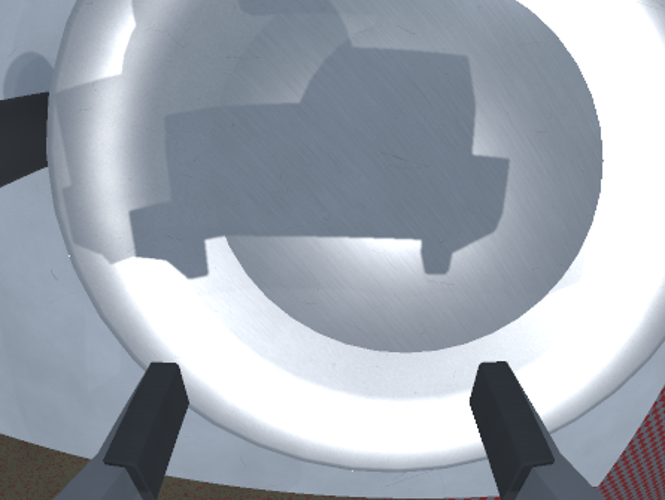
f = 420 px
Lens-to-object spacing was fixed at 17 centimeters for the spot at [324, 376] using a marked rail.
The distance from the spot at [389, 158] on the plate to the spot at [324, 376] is 9 centimeters.
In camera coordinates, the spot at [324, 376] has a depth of 17 centimeters.
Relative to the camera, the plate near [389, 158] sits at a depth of 14 centimeters.
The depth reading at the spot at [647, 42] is 11 centimeters.
